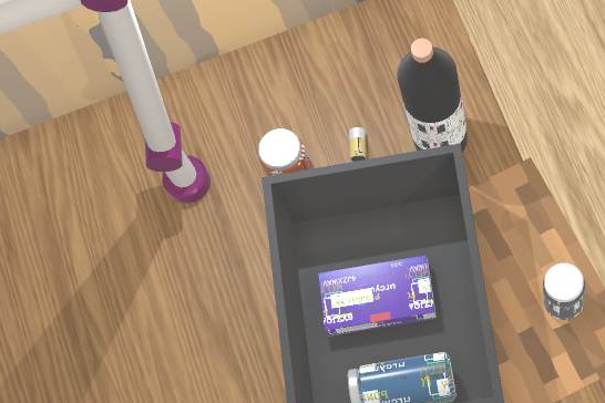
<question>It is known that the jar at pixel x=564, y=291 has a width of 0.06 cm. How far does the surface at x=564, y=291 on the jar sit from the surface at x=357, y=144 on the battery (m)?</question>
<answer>roughly 0.44 meters</answer>
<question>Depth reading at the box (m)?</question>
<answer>roughly 2.05 meters</answer>
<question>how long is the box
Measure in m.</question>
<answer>roughly 0.17 meters</answer>
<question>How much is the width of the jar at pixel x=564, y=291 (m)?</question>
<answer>That 0.06 cm doesn't fit this picture. I'd estimate 0.06 meters.</answer>
